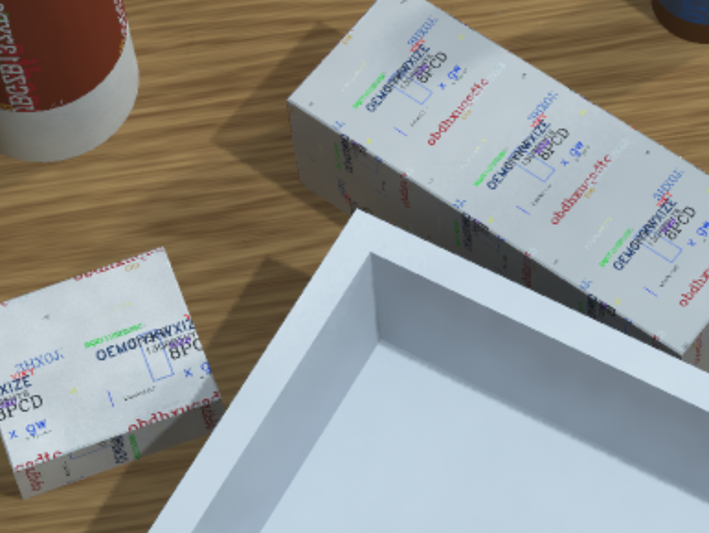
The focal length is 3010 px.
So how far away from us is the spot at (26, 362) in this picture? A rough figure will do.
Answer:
117 cm
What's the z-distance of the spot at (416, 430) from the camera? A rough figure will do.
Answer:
117 cm
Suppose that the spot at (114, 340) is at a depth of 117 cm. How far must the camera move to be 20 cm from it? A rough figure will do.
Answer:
97 cm
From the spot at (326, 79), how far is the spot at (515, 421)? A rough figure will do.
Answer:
15 cm
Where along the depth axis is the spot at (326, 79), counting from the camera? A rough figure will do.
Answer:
117 cm
